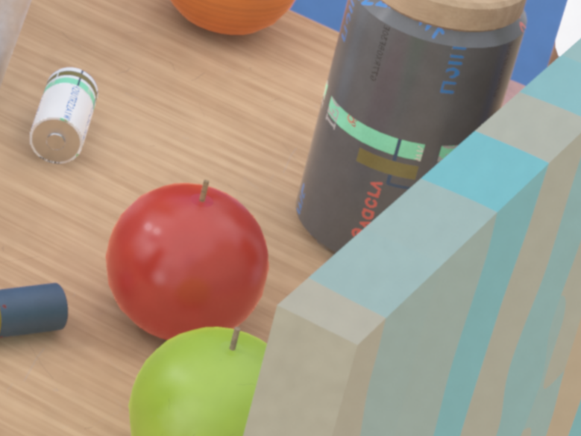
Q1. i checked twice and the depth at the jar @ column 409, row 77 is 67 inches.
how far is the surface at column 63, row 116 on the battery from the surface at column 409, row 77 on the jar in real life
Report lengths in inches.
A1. 9.5 inches

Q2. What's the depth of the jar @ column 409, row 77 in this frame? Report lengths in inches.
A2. 67 inches

